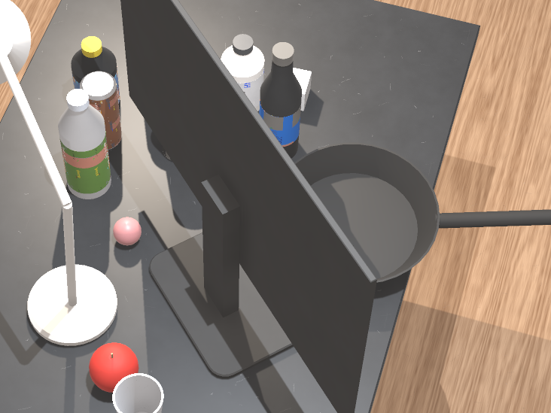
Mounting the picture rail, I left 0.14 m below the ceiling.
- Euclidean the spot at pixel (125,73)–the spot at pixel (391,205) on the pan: 0.5 m
